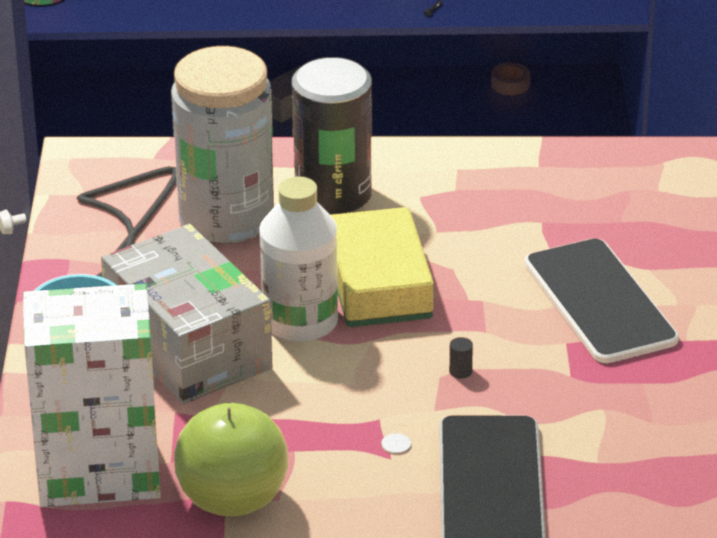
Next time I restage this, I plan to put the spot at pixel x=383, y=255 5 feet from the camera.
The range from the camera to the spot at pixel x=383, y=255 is 7.4 feet.
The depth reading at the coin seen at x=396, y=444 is 7 feet.
